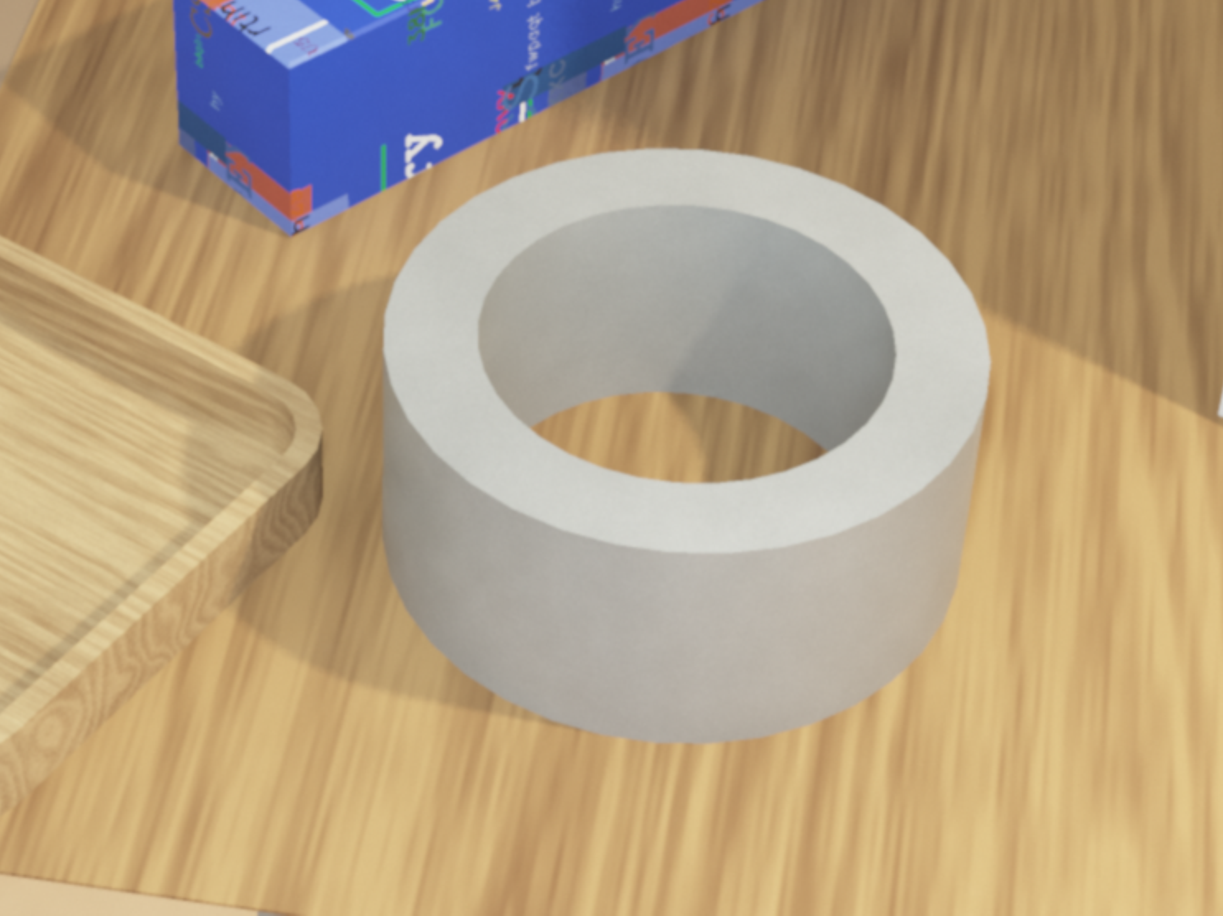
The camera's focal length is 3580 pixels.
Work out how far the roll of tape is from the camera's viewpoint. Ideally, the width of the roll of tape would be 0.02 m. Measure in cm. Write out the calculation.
Physical size ≈ 10.6 cm
Endpoints: (382, 440), (975, 451)
Apparent size = √((975 − 382)² + (451 − 440)²) = 593 px
Depth = focal length × physical size / apparent size = 3580 × 10.6 / 593 = 64.0 cm
